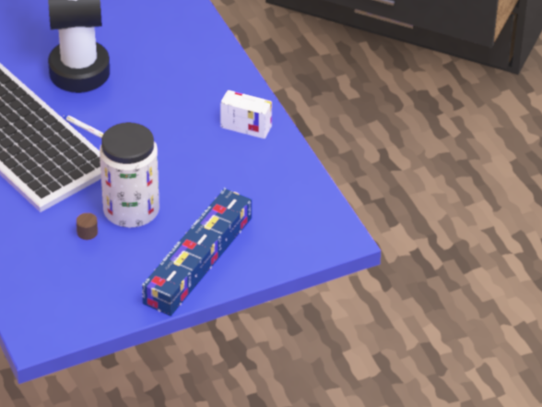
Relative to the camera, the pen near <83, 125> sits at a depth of 303 cm.
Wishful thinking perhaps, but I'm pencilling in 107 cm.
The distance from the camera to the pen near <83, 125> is 303 cm.
